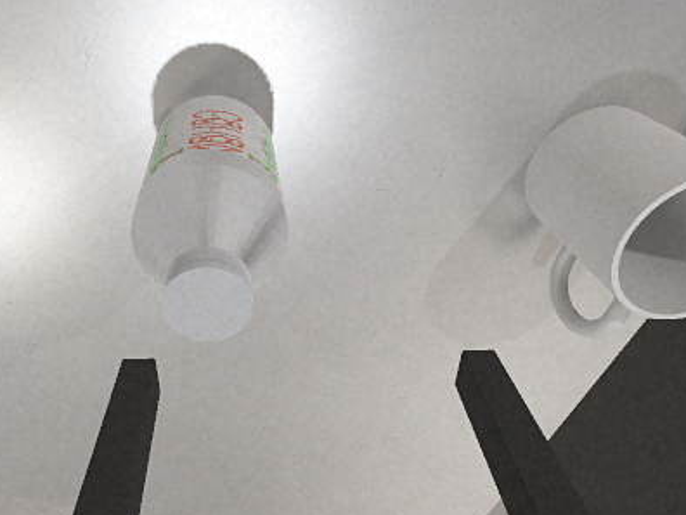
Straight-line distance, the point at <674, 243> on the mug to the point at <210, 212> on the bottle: 26.3 centimetres.
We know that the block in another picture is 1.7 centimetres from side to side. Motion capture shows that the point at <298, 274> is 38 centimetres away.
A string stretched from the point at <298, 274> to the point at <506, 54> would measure 17.5 centimetres.
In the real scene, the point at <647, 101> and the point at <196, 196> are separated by 27.6 centimetres, point to point.
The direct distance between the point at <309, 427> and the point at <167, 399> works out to 11.1 centimetres.
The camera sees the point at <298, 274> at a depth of 38 centimetres.
